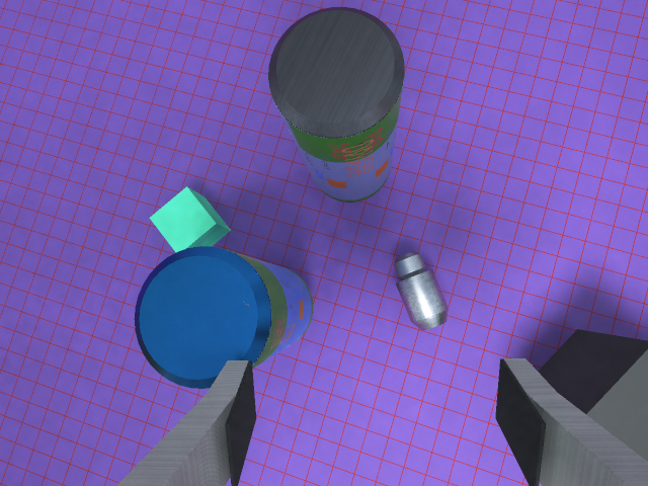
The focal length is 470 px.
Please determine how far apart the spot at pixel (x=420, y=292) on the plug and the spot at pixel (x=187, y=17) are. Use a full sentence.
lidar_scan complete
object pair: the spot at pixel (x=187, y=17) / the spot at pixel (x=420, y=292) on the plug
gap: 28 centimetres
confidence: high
The straight-line distance between the spot at pixel (x=420, y=292) on the plug and the spot at pixel (x=187, y=17) is 28 centimetres.
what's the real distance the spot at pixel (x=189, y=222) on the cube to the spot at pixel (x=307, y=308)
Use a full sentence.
Measured point to point, the spot at pixel (x=189, y=222) on the cube and the spot at pixel (x=307, y=308) are 9.9 centimetres apart.
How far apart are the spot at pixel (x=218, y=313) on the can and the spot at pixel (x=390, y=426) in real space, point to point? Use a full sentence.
The direct distance between the spot at pixel (x=218, y=313) on the can and the spot at pixel (x=390, y=426) works out to 18.6 centimetres.
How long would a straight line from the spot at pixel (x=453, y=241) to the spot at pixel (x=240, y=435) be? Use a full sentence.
Measured point to point, the spot at pixel (x=453, y=241) and the spot at pixel (x=240, y=435) are 22 centimetres apart.
